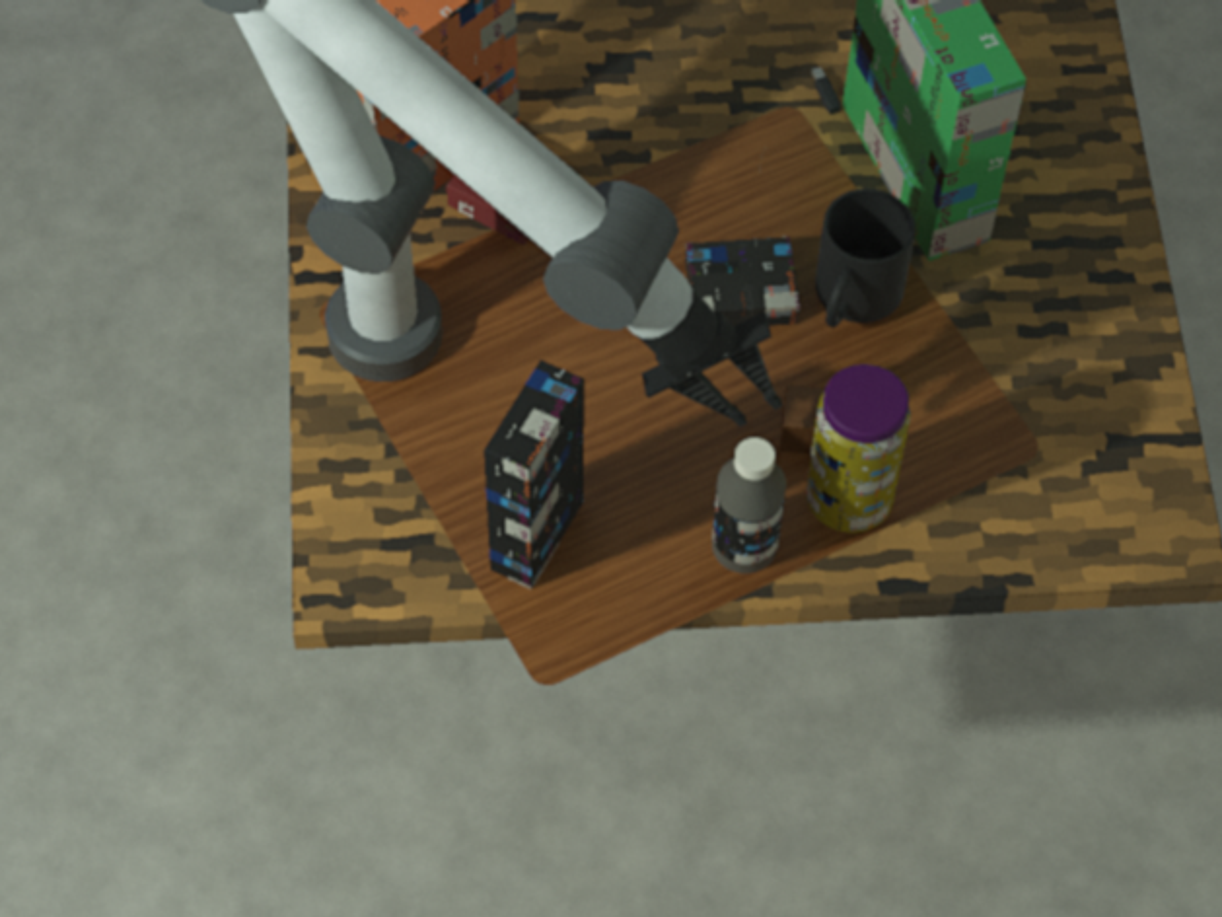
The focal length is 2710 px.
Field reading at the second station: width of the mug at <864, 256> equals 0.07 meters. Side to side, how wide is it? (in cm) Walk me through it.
Actual span = 7.0 cm (your figure)
There's nothing to calculate: the width is 7.0 cm.
